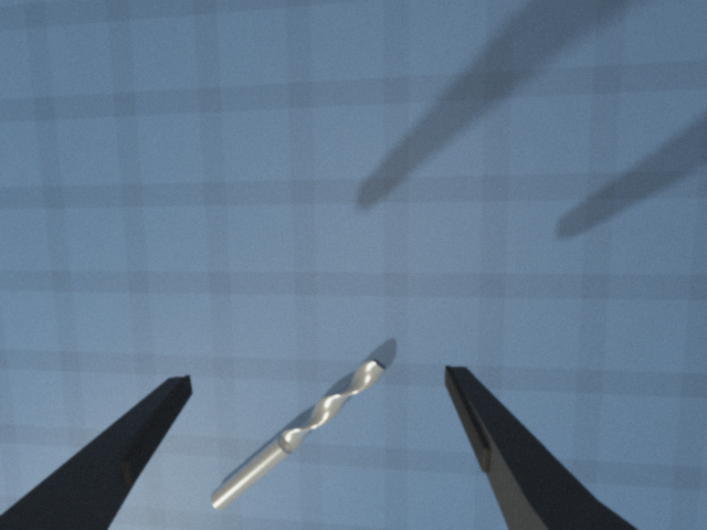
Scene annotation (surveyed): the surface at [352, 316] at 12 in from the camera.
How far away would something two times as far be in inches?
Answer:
24 in.
